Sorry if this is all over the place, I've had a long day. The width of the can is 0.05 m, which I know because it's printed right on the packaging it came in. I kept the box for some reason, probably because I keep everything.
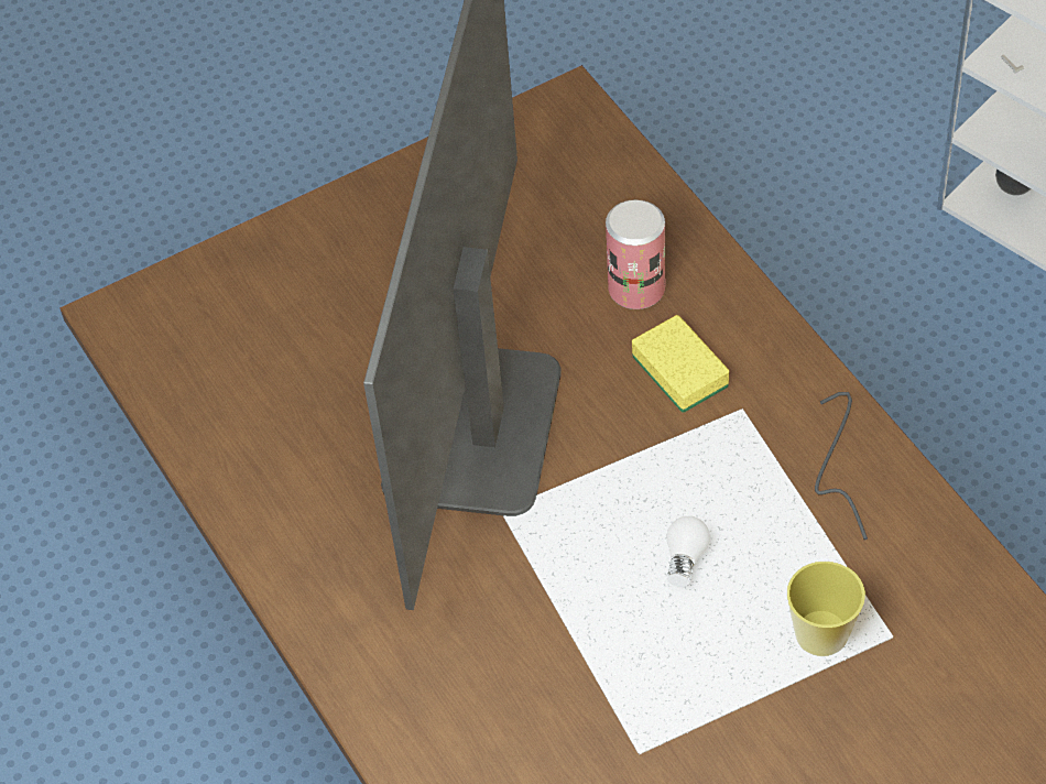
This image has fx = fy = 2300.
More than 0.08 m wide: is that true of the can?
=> no
